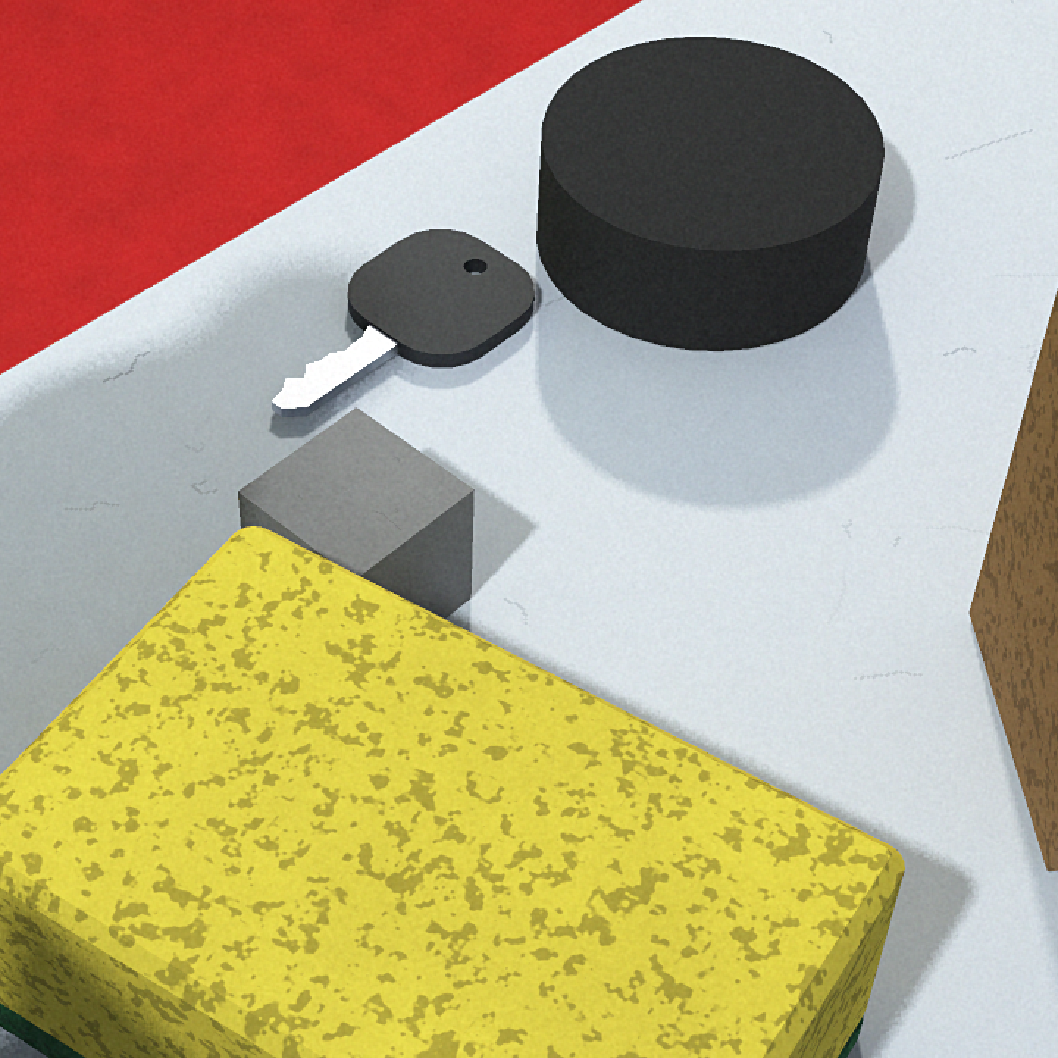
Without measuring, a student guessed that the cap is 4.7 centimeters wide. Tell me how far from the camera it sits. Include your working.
Real size: about 5.4 cm
Edges: (539, 175), (872, 212)
Size in pixels = sqrt((872 - 539)^2 + (212 - 175)^2) = 335 px
Focal length: about 2330 px
Depth = focal length * real size / size in pixels = 2330 * 5.4 / 335 = 37.6 cm
